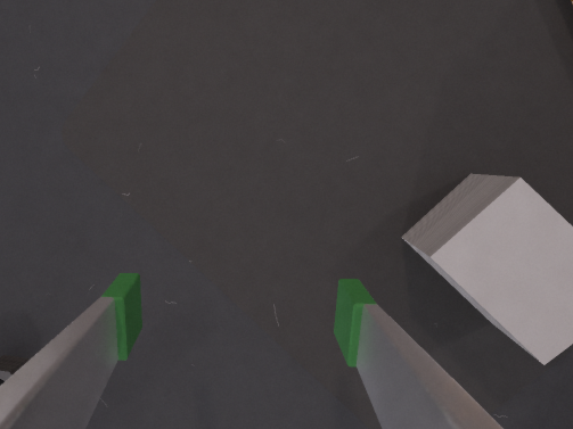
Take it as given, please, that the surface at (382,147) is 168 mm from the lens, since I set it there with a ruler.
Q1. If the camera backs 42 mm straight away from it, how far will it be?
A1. 210 mm.

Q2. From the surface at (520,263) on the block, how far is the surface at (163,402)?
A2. 174 mm.

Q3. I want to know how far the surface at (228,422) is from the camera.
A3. 189 mm.

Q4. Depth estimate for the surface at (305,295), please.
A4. 178 mm.

